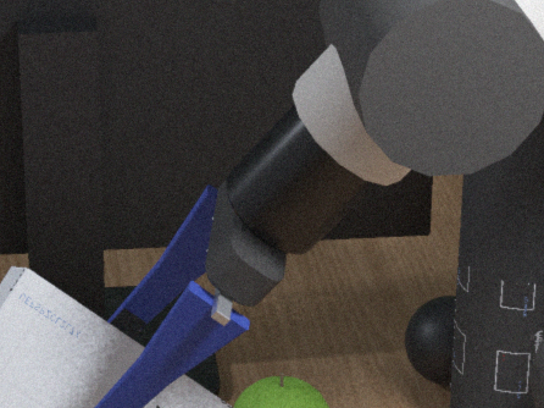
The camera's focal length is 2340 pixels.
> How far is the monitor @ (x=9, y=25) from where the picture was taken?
1.64 meters.
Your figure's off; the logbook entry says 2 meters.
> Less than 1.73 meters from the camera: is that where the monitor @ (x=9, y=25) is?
No.
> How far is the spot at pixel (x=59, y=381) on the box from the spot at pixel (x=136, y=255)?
I get 0.66 meters.
